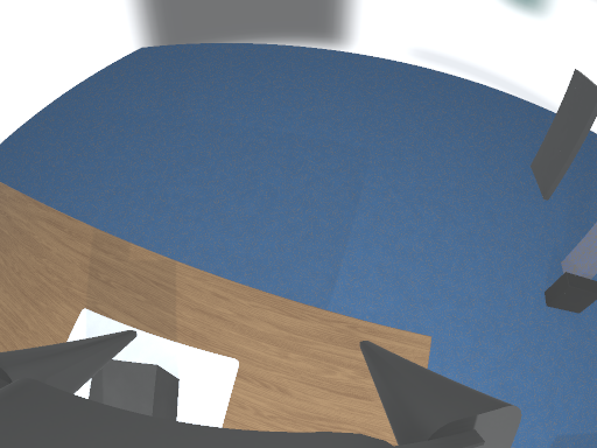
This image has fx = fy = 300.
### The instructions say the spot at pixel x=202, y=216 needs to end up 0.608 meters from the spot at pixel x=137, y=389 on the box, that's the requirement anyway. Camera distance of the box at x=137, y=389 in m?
Approx. 0.34 meters

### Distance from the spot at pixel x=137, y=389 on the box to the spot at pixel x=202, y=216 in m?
Approx. 1.442 meters

